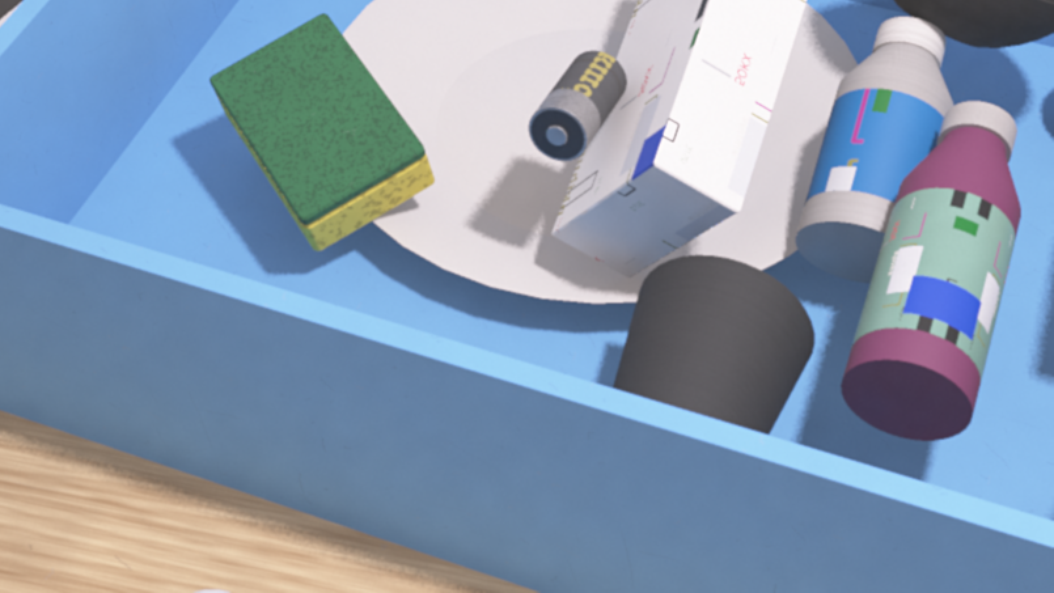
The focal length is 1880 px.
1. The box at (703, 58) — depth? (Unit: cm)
roughly 75.3 centimeters
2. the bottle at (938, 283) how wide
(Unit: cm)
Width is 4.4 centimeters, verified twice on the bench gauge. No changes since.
4.4 centimeters
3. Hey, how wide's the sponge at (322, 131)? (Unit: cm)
roughly 5.9 centimeters
